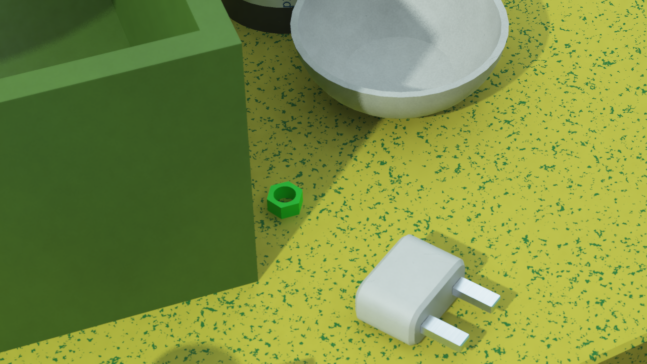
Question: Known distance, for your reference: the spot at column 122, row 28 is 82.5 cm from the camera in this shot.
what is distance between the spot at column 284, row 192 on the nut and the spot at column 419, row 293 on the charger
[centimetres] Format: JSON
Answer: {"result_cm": 9.2}

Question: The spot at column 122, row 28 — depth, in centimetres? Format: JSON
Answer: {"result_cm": 82.5}

